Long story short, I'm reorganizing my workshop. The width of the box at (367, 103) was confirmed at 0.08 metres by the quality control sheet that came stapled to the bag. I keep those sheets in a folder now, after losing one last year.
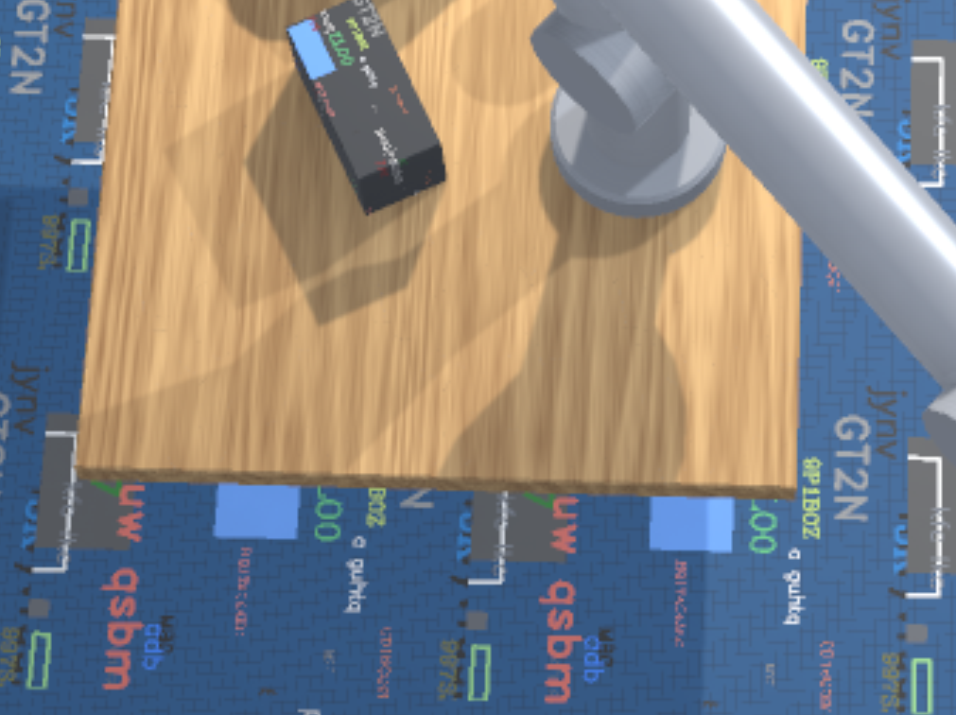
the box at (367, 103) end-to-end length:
0.17 metres.
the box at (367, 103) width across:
0.08 metres.
